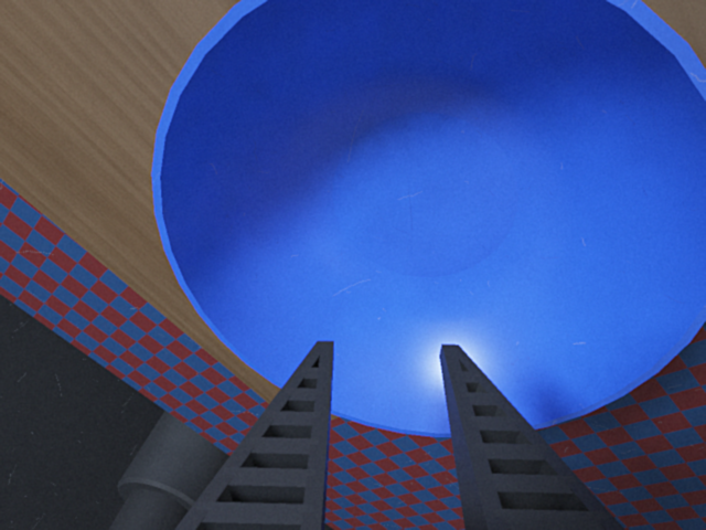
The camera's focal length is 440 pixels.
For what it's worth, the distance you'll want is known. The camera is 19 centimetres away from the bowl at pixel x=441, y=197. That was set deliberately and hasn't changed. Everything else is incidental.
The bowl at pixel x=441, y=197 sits 19 centimetres from the camera.
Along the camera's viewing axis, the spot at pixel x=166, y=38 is 18 centimetres out.
